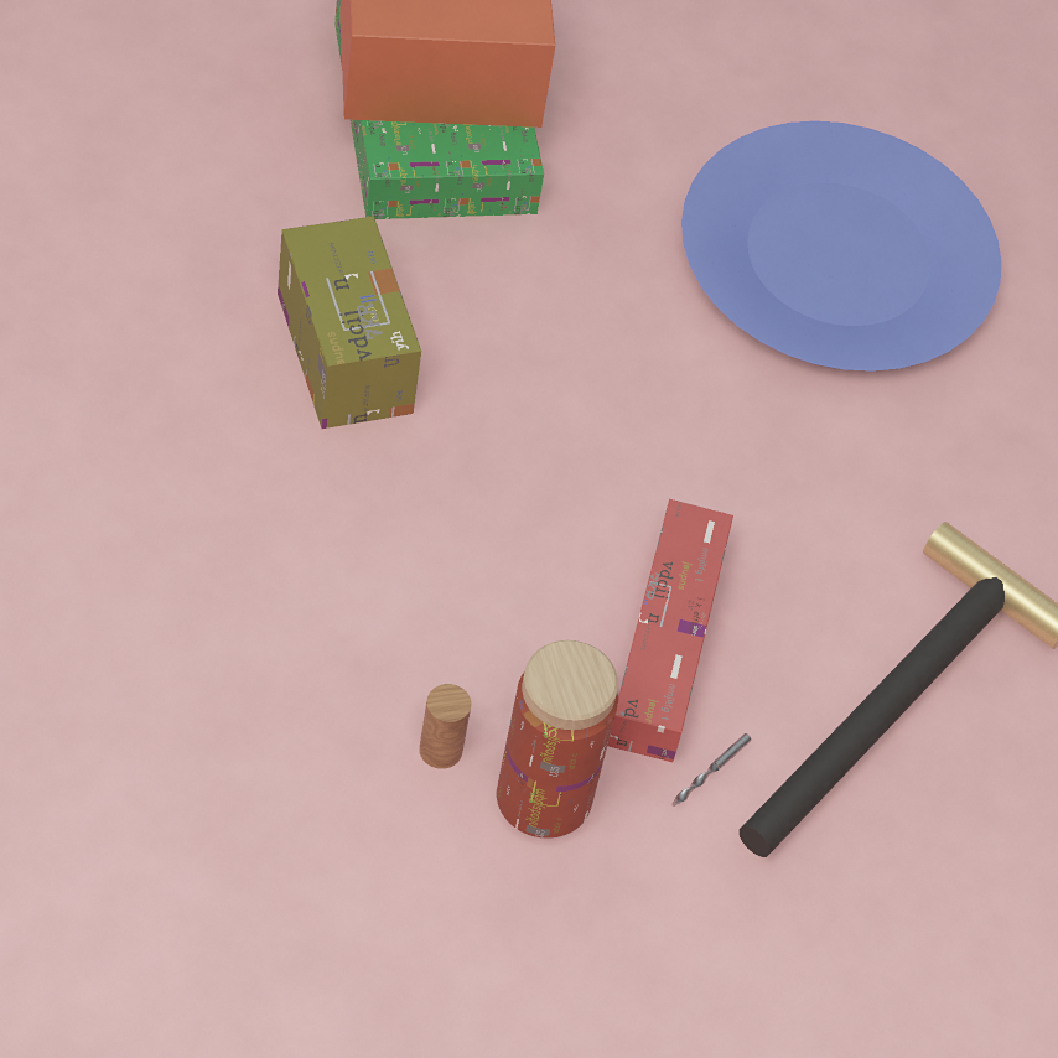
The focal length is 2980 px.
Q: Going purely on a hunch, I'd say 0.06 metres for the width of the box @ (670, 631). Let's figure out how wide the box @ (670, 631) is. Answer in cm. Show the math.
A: Distance from the camera ≈ 190.2 cm
Endpoints: (638, 622), (704, 638)
Size in the image = √((704 - 638)² + (638 - 622)²) = 68 px
Actual size = distance from the camera × size in the image / focal length = 190.2 × 68 / 2980 = 4.3 cm
